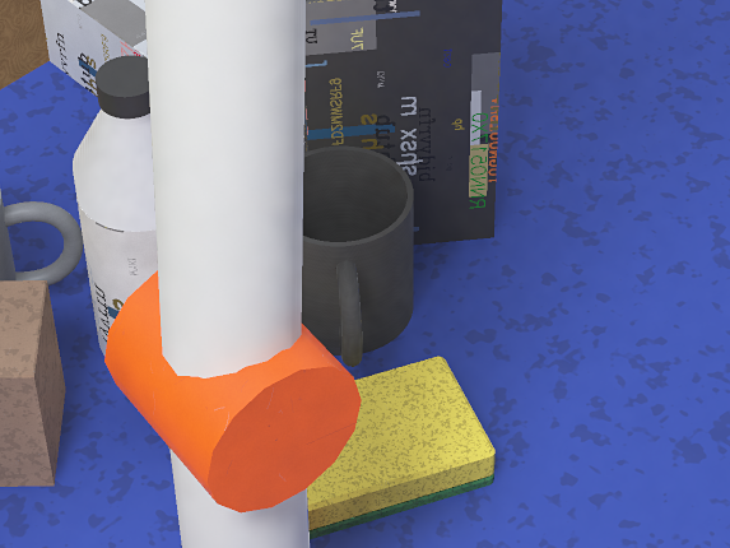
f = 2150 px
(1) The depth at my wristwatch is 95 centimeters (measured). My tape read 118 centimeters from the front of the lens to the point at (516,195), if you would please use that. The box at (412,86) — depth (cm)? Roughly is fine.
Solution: 107 centimeters
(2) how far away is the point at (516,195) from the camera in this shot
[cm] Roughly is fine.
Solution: 118 centimeters
